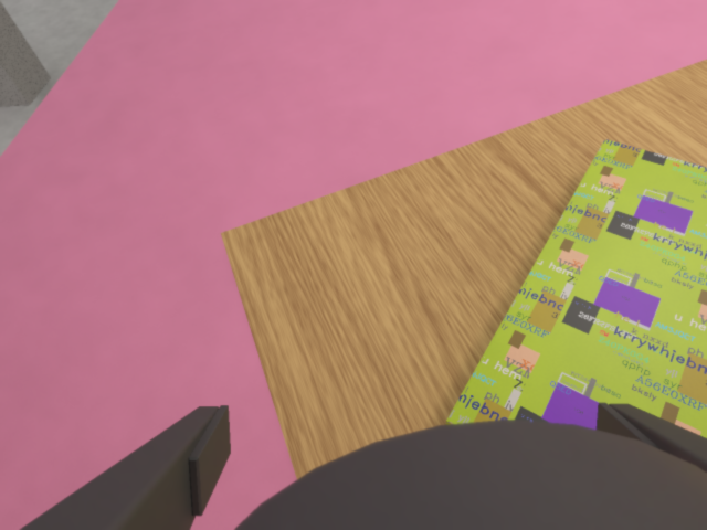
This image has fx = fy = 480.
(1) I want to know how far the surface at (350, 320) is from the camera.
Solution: roughly 9 in
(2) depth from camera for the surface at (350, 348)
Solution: roughly 9 in
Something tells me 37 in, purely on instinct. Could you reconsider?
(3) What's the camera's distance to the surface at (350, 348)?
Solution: roughly 9 in
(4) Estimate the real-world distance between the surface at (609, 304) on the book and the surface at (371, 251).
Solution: roughly 5 in
